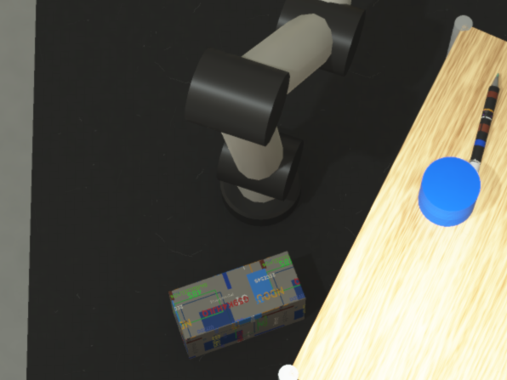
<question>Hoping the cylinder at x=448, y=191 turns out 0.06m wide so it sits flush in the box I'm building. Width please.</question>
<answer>roughly 0.05m</answer>
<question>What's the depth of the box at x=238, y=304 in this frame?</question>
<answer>Looks like 1.91m.</answer>
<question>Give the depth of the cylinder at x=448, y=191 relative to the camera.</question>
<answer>Maybe 1.22m.</answer>
